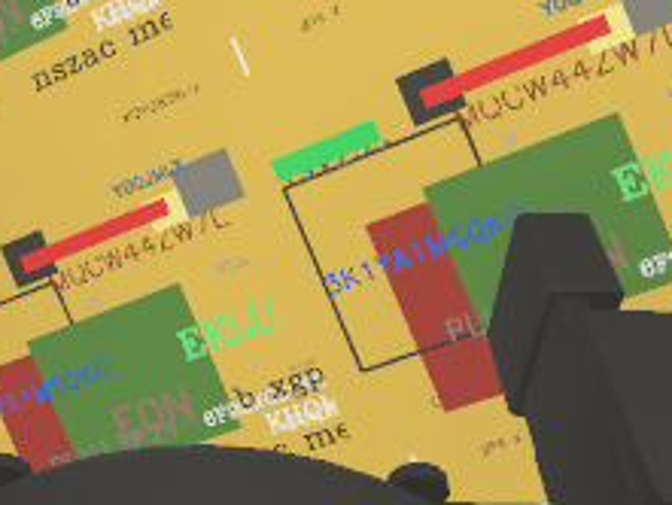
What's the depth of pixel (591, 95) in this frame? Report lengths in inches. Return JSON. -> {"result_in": 5.9}
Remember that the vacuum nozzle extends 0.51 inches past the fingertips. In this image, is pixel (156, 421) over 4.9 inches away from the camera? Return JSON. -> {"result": true}
